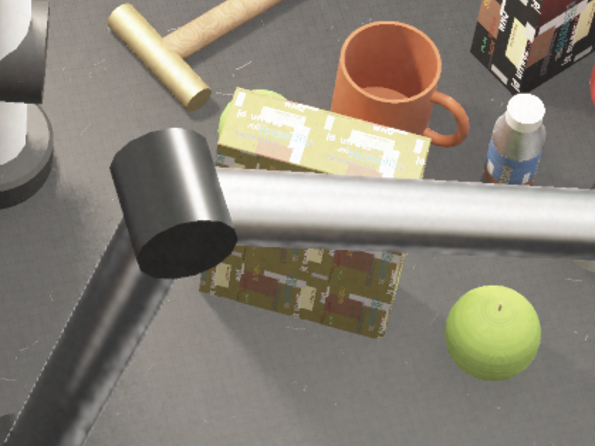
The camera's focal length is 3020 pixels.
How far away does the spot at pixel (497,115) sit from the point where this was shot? approx. 258 cm
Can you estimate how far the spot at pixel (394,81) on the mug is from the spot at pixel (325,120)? approx. 28 cm
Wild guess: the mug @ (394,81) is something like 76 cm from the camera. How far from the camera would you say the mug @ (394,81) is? approx. 257 cm
